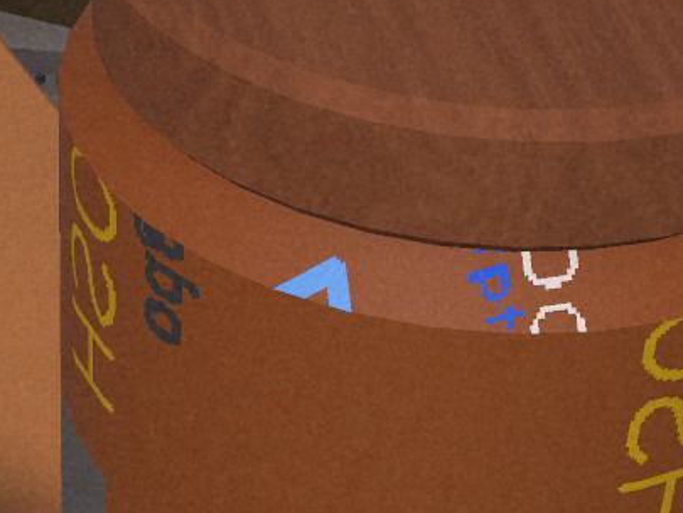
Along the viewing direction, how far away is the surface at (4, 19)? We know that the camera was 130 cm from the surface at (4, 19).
130 cm.
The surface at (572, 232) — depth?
Approx. 18.3 cm.
